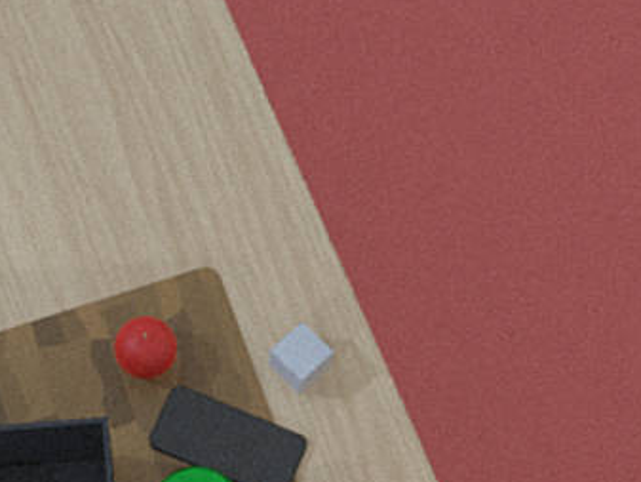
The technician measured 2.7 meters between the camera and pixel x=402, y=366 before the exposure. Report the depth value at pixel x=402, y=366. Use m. 2.7
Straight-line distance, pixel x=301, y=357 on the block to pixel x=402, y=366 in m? 0.79
